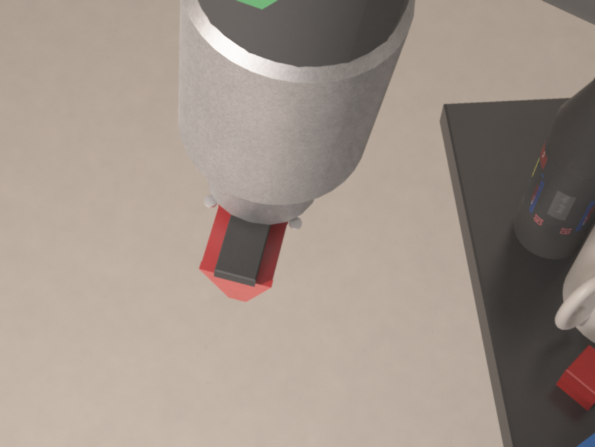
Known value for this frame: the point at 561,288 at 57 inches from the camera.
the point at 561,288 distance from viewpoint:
57 inches.
